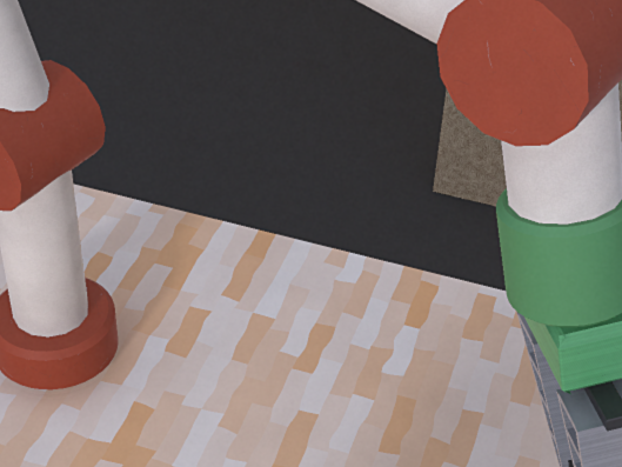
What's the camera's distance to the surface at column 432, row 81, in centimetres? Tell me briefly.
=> I'd estimate 273.3 cm.
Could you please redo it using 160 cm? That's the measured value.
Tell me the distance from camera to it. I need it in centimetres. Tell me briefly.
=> The camera is 160 cm from the surface at column 432, row 81.
